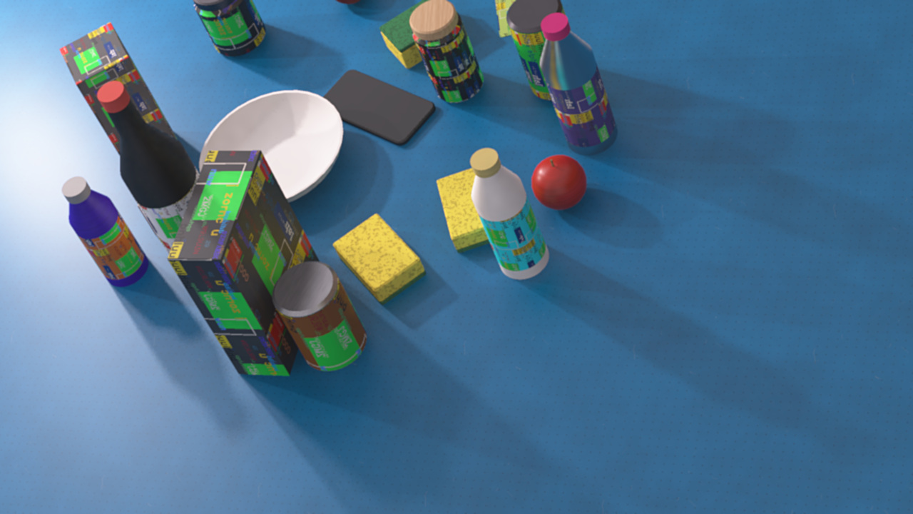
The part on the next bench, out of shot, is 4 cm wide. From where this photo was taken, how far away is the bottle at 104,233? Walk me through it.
True span ≈ 5.4 cm
Opposite edges: (82, 243), (122, 217)
Span in the image = sqrt((122 - 82)^2 + (243 - 217)^2) = 48 px
Focal length ≈ 2010 px
Depth = focal length * true span / span in the image = 2010 * 5.4 / 48 = 226.1 cm
